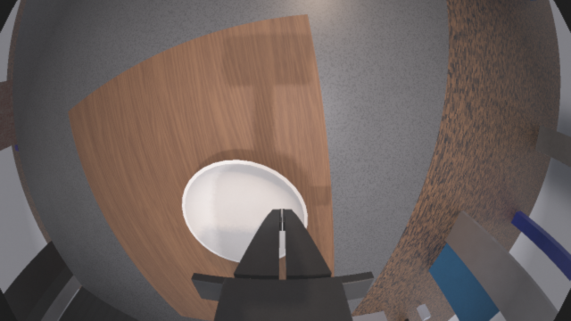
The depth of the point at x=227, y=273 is 0.241 m.
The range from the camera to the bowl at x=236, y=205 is 0.195 m.
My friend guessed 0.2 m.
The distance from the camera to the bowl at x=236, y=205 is 0.195 m.
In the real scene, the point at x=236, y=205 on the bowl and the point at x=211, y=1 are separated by 0.208 m, point to point.
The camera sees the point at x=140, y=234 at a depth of 0.221 m.
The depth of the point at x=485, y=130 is 0.829 m.
